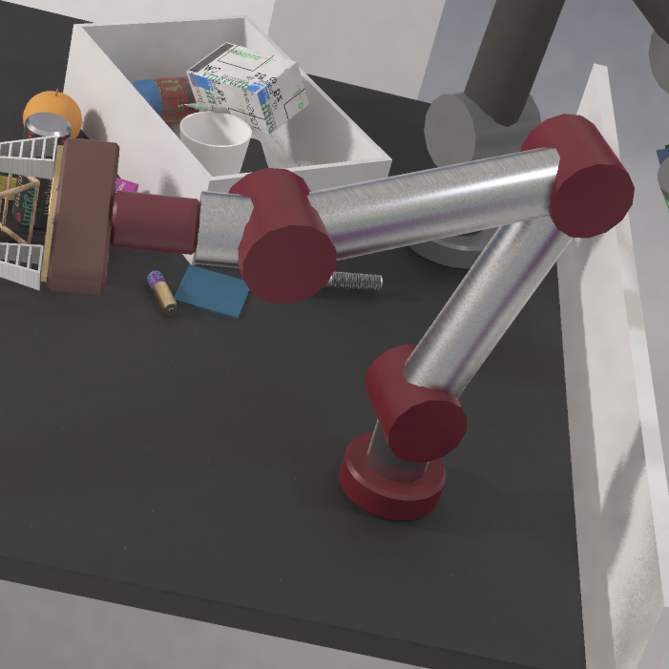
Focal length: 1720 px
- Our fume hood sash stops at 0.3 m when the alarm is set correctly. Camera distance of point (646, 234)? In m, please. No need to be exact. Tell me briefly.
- Maybe 4.2 m.
